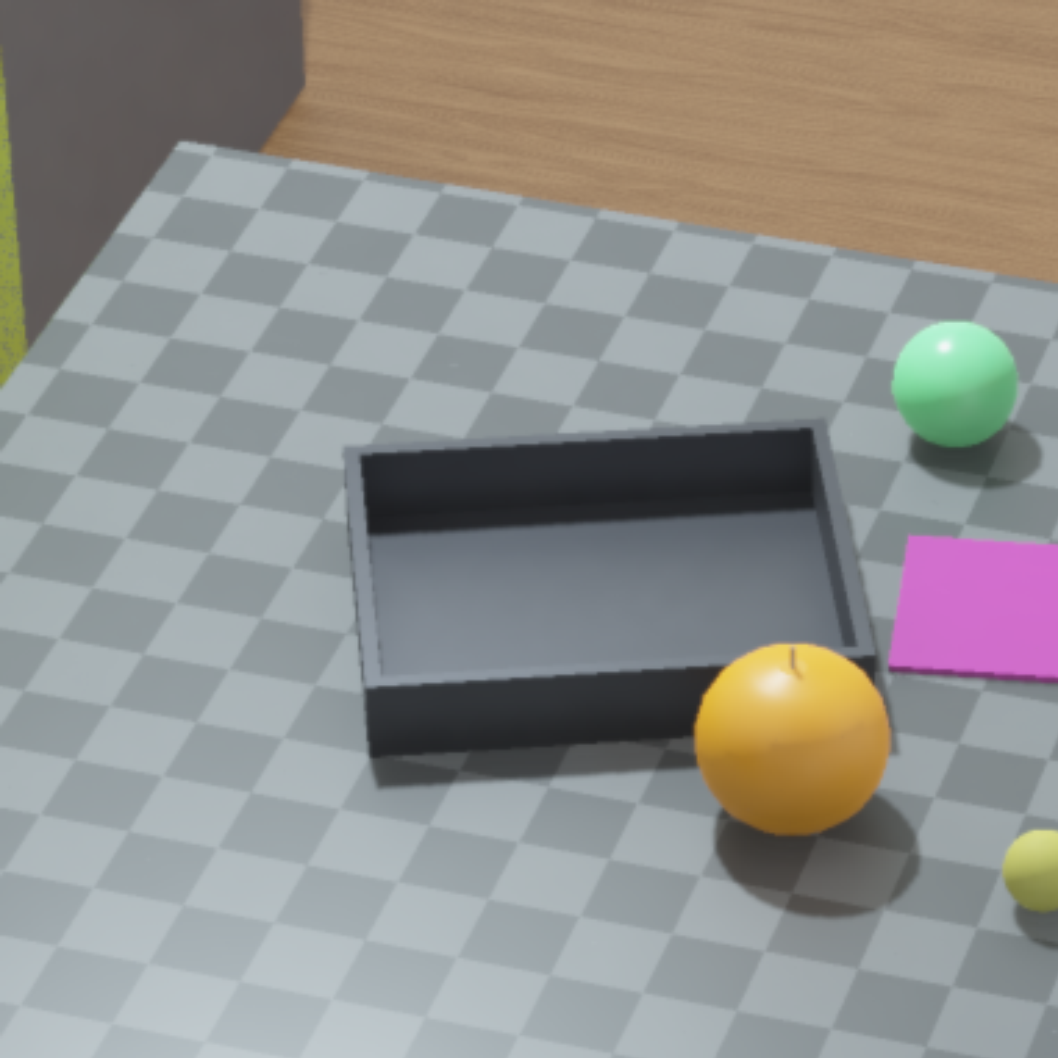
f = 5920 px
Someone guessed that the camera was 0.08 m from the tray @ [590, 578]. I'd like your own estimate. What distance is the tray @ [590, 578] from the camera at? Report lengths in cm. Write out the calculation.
Physical span ≈ 21.4 cm
Opposite edges: (357, 602), (856, 570)
Span in pixels = √((856 - 357)² + (602 - 570)²) = 500 px
Depth = focal length · physical span / span in pixels = 5920 · 21.4 / 500 = 253.4 cm
